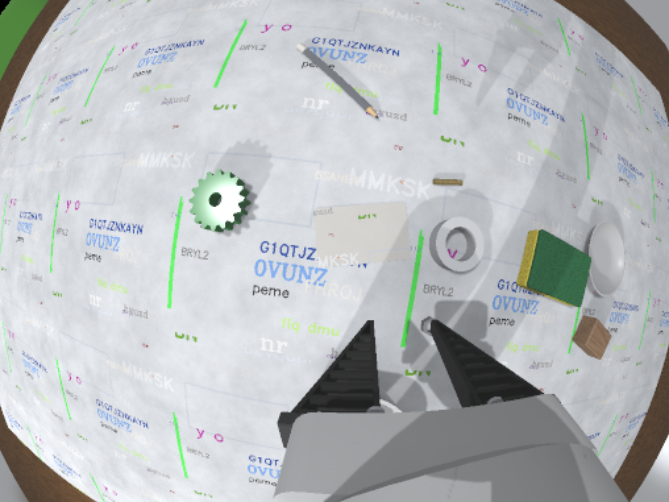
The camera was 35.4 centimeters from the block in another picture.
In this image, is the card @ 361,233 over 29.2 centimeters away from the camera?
nope
